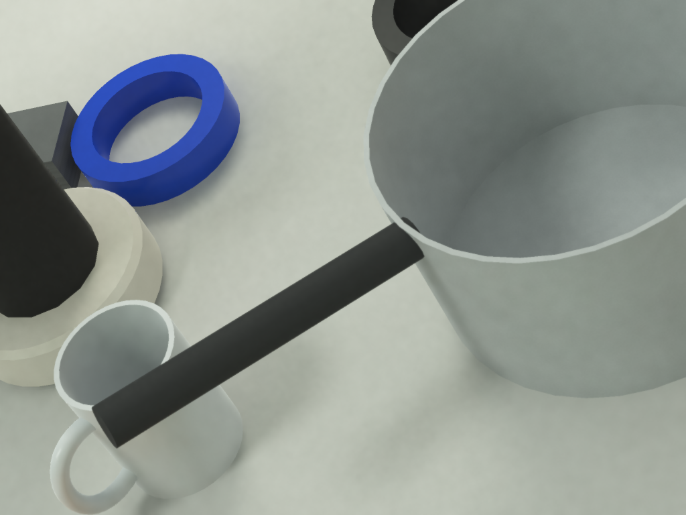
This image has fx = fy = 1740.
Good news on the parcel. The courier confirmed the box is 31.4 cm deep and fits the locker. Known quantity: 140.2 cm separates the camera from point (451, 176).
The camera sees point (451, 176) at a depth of 140.2 cm.
